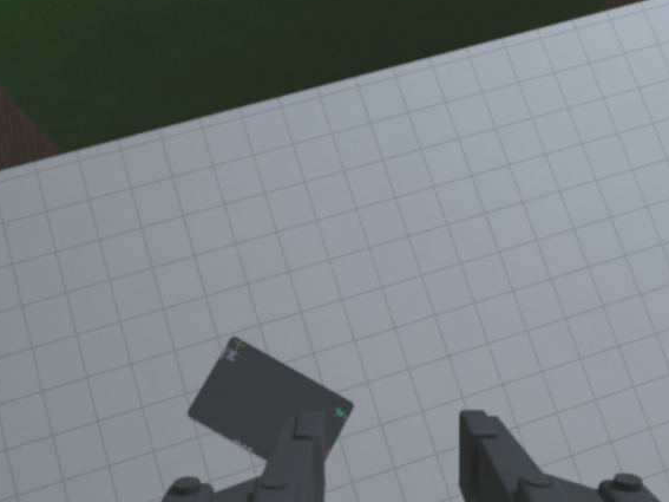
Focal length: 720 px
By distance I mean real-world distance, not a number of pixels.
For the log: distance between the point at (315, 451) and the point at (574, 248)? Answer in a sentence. That's roughly 35 centimetres.
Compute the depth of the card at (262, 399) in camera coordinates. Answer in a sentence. It's roughly 43 centimetres from the lens.
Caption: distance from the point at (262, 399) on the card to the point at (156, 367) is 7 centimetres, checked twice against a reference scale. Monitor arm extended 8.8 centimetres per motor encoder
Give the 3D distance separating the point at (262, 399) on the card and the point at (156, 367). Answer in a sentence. The stated value is 7 centimetres.
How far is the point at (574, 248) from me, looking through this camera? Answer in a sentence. The depth is 49 centimetres.
